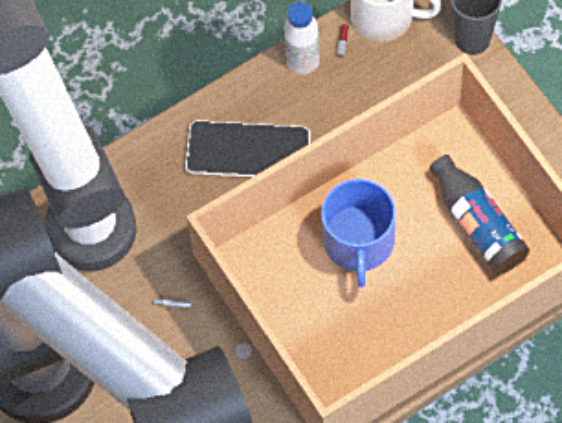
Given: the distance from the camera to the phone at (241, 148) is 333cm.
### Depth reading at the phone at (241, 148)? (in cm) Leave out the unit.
333

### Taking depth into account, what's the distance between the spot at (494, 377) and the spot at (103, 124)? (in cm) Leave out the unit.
91

